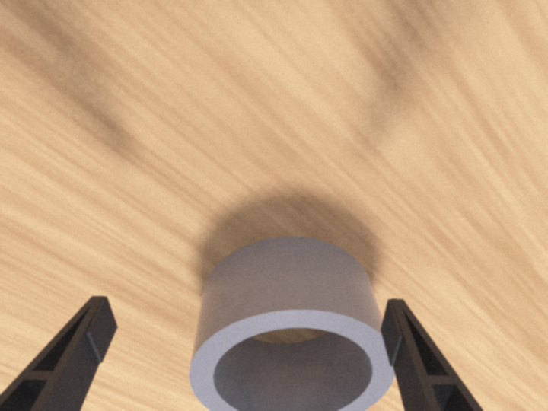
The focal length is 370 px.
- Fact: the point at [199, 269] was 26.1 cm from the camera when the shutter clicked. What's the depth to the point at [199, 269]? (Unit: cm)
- Based on your figure, 26.1 cm.
